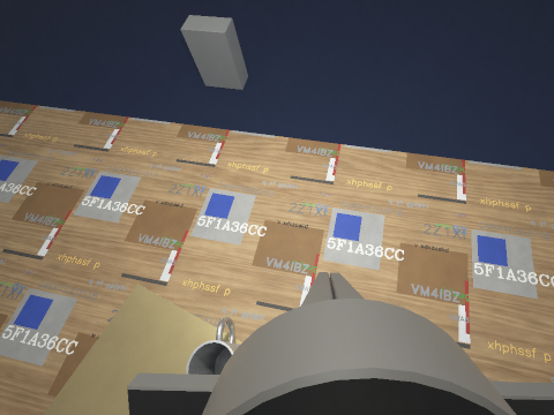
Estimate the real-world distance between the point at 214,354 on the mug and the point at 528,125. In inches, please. Roughly 74.5 inches.
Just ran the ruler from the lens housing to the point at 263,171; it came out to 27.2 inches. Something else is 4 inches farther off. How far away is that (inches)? 31.2 inches.
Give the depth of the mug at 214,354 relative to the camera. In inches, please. Roughly 19.9 inches.
